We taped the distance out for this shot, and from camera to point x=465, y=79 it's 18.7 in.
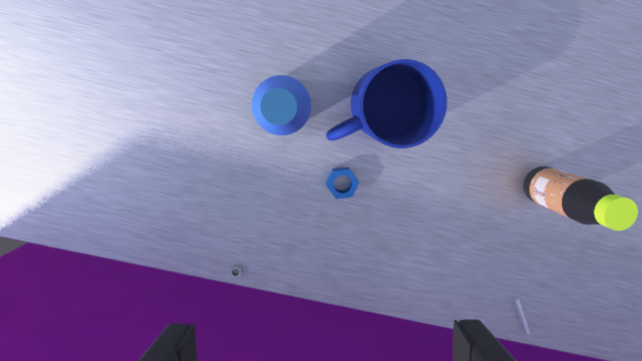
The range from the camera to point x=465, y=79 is 18.7 in.
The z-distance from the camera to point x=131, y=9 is 17.7 in.
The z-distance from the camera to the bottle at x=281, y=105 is 13.7 in.
